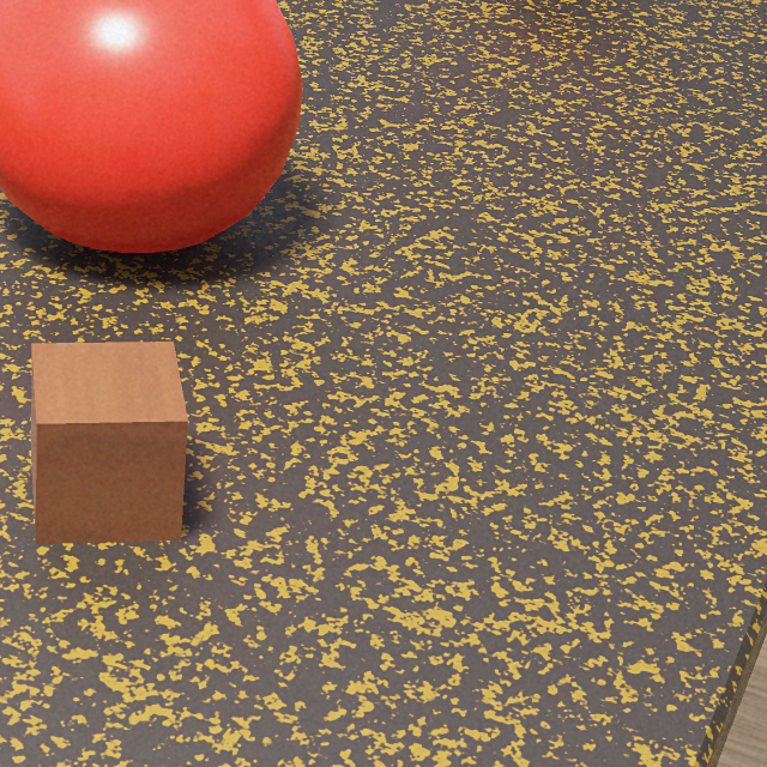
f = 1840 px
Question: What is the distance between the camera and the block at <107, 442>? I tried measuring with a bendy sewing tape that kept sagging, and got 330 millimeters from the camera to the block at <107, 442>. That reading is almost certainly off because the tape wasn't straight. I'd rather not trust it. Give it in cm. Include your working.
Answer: Actual span ~ 3.0 cm
Endpoints: (31, 443), (186, 441)
Apparent span = sqrt((186 - 31)**2 + (443 - 441)**2) = 155 px
Depth = focal length * actual span / apparent span = 1840 * 3.0 / 155 = 35.6 cm
